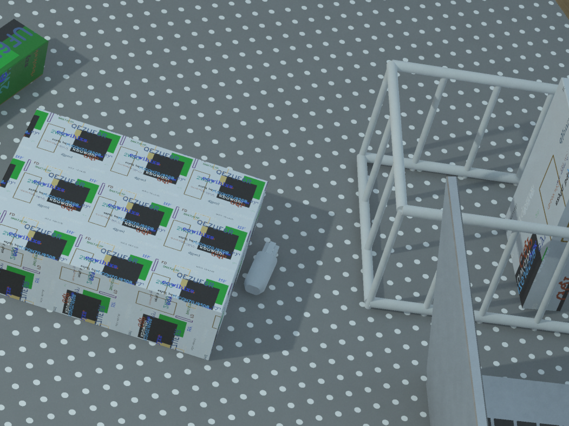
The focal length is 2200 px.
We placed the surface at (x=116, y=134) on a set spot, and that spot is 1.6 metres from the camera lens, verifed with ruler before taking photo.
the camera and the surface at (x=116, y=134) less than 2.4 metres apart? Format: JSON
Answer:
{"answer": true}
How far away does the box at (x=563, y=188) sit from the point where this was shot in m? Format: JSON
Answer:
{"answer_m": 1.6}
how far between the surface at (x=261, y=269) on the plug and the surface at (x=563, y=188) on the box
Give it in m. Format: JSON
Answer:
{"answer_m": 0.2}
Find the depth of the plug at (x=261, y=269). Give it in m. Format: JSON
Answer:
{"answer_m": 1.6}
